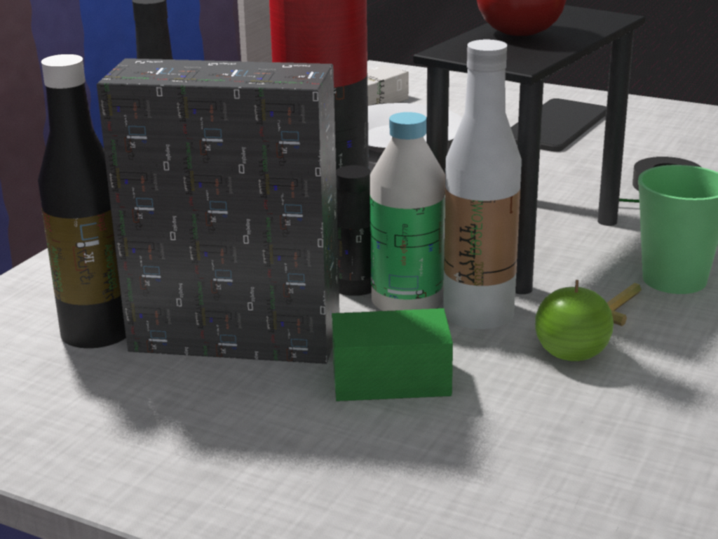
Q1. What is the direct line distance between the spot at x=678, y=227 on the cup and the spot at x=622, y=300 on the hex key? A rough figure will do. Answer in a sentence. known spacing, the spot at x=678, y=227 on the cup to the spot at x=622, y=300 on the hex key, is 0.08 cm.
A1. It looks closer to 0.08 meters, so I'd double-check that 0.08 cm.

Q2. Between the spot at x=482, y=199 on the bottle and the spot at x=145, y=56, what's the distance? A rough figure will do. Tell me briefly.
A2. approx 0.34 meters

